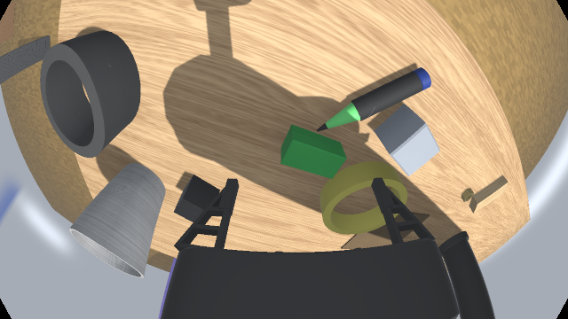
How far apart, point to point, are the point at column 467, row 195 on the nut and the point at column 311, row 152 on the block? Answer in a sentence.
In the real scene, the point at column 467, row 195 on the nut and the point at column 311, row 152 on the block are separated by 0.27 m, point to point.
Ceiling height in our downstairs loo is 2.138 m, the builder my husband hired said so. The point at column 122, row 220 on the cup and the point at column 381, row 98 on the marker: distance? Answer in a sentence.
The segment joining the point at column 122, row 220 on the cup and the point at column 381, row 98 on the marker has a length of 0.225 m.
